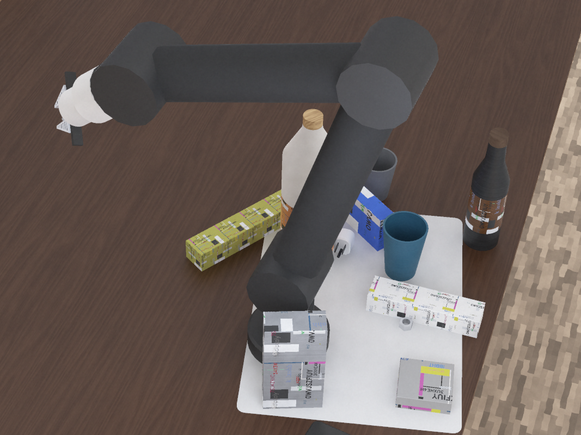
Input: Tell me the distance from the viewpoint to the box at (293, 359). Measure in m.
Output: 1.79 m
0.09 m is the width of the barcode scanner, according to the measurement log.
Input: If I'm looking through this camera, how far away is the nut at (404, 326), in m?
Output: 1.98 m
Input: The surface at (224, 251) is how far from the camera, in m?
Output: 2.07 m
